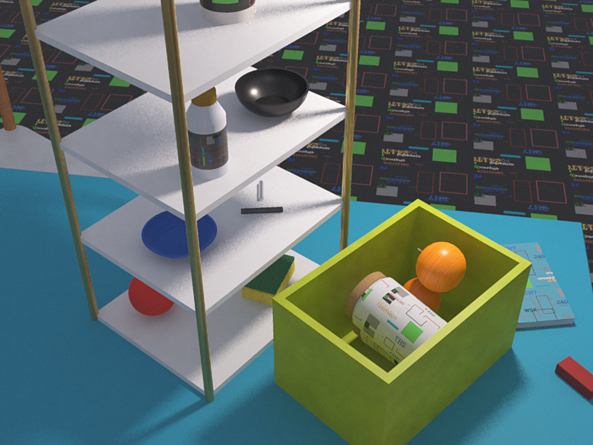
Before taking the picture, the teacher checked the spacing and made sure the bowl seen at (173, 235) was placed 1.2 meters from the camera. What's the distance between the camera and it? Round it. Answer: 1.2 meters
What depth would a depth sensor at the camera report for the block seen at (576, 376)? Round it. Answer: 1.2 meters
